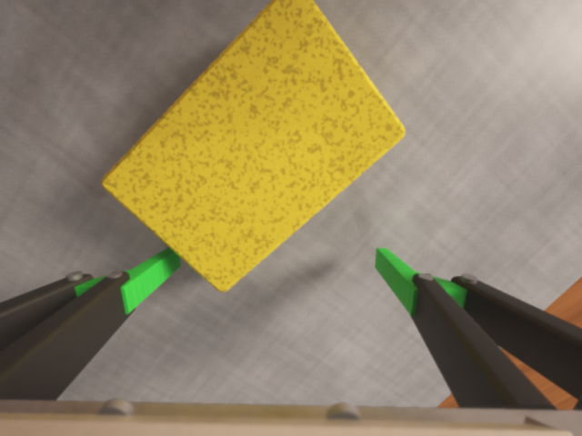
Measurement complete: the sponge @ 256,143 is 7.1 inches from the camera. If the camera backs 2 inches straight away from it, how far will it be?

That comes to 9.1 inches.

